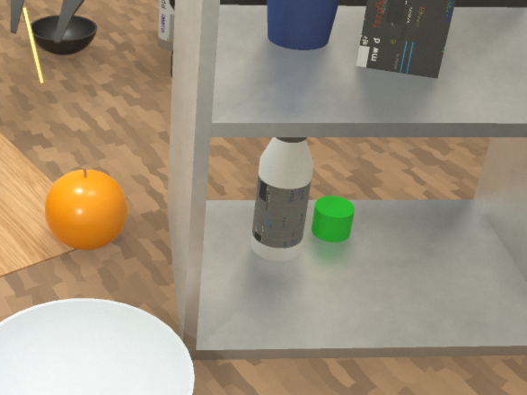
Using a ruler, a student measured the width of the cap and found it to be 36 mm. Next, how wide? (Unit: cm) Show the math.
Actual size = 3.6 cm (given)
Answer: 3.6 cm
